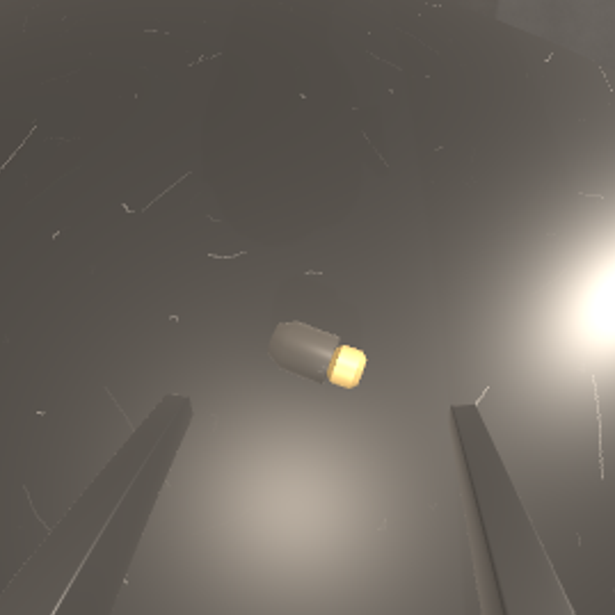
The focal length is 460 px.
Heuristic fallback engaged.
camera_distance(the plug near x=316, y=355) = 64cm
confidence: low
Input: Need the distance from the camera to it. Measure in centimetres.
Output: 19.2 cm
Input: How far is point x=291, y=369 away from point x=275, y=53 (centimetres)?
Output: 27.1 cm
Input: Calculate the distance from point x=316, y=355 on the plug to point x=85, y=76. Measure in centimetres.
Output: 29.4 cm
